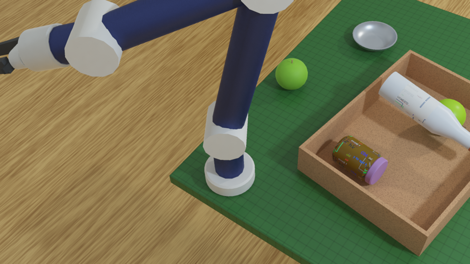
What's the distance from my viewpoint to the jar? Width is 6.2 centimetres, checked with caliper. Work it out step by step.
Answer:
Physical size ≈ 6.2 cm (as stated)
Opposite edges: (350, 172), (368, 146)
Size in pixels = √((368 - 350)² + (172 - 146)²) = 32 px
Focal length ≈ 550 px
Distance = focal length × physical size / size in pixels = 550 × 6.2 / 32 = 106.6 cm
